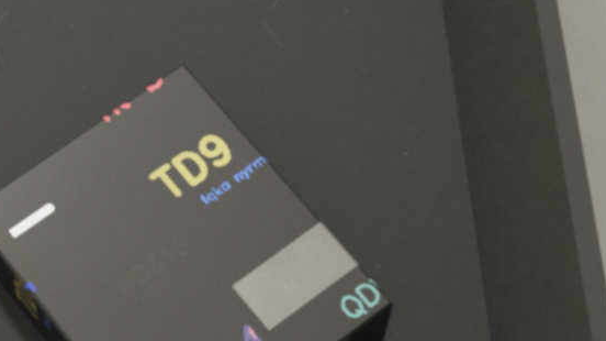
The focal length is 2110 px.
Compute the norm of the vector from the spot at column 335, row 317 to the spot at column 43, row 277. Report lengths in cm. 7.9 cm
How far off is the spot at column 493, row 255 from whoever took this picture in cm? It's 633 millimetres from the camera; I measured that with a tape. 63.3 cm
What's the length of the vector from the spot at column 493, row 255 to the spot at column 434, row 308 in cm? 2.9 cm
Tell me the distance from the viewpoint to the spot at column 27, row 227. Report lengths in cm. 62.1 cm
